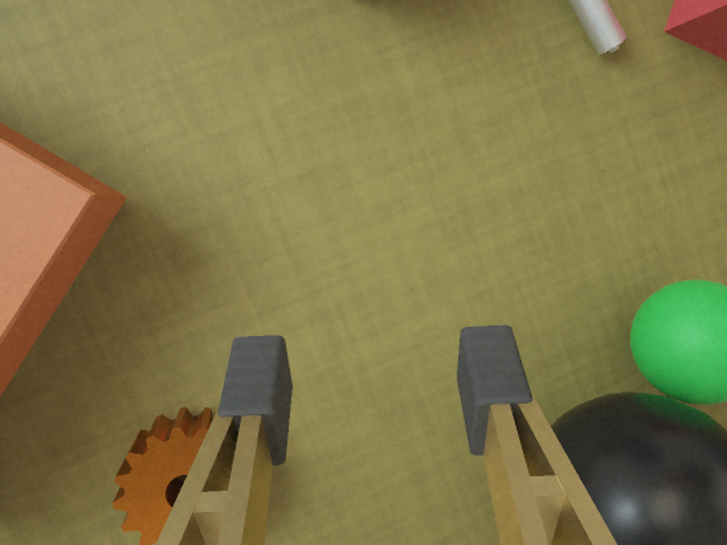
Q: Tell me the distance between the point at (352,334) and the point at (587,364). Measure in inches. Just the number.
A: 3.5
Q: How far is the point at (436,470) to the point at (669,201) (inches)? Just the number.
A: 5.2
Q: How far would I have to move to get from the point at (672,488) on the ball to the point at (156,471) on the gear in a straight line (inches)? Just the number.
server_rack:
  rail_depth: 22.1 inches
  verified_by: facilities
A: 5.7
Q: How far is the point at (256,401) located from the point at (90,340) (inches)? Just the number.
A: 5
